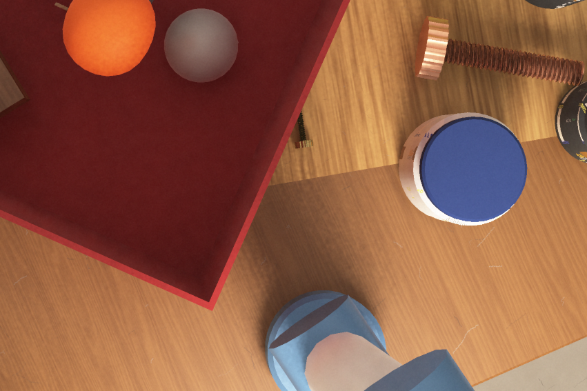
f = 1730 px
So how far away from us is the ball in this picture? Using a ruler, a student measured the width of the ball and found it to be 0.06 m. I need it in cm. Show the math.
Actual span ≈ 6.0 cm (given)
Edges: (164, 45), (237, 45)
Span in pixels = 237 − 164 = 73 px
Depth = focal length × actual span ÷ span in pixels = 1730 × 6.0 ÷ 73 = 142.2 cm
